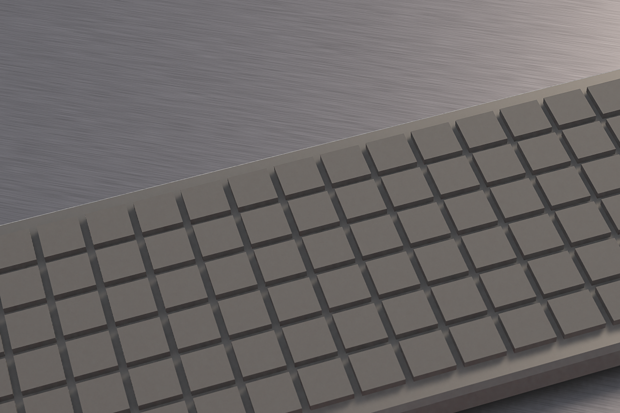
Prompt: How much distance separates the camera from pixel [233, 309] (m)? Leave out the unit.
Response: 0.564

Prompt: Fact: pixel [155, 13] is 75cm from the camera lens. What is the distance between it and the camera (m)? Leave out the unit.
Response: 0.75

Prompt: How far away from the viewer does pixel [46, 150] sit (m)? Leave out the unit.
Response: 0.695

